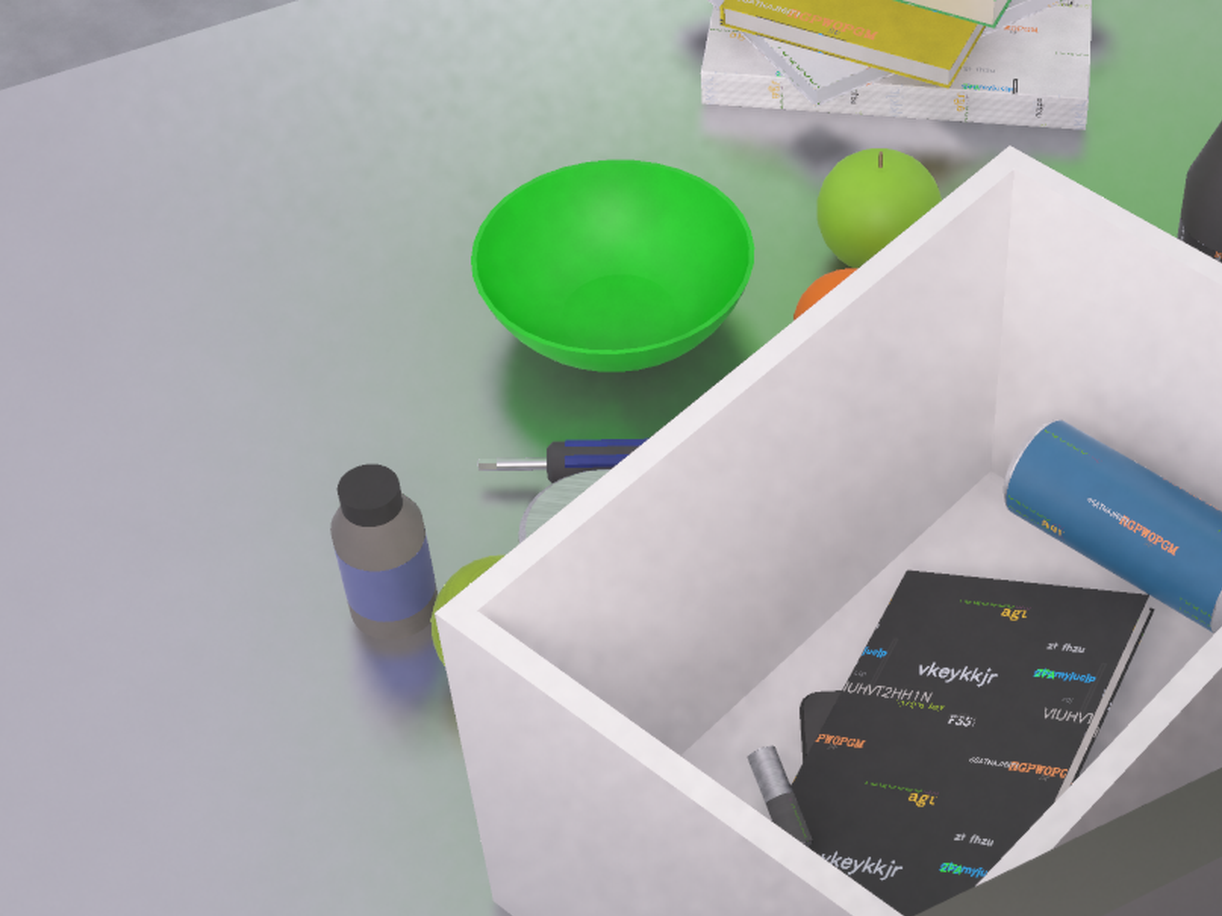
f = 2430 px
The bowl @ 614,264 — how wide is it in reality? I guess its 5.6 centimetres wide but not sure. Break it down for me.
Distance ≈ 137.0 cm
Endpoints: (471, 265), (753, 265)
Apparent span = 753 - 471 = 282 px
Physical span = distance × apparent span / focal length = 137.0 × 282 / 2430 = 15.9 cm
